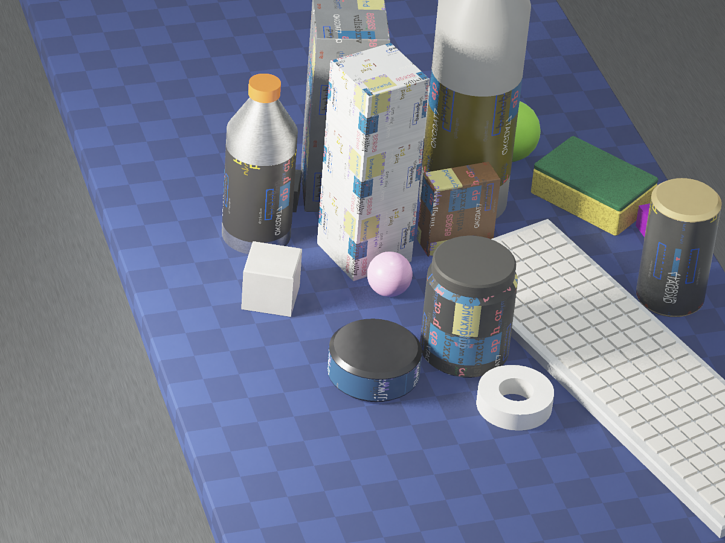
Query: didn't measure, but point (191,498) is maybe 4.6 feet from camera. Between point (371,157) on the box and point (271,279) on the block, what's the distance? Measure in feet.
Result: I get 0.5 feet.
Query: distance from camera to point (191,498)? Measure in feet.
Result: Roughly 11.8 feet from the viewpoint.
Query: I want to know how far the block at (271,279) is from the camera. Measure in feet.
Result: Roughly 8.8 feet from the viewpoint.
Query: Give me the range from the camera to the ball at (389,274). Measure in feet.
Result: Depth: 8.9 feet.
